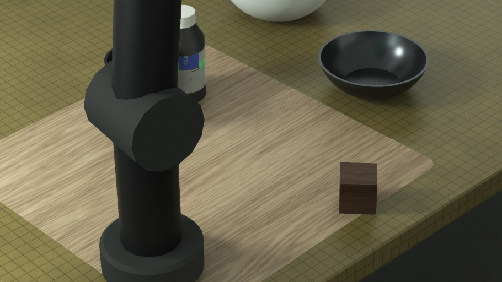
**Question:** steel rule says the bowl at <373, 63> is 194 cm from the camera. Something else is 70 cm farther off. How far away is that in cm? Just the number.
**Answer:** 264

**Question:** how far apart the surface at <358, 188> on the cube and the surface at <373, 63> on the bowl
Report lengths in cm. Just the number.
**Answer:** 35

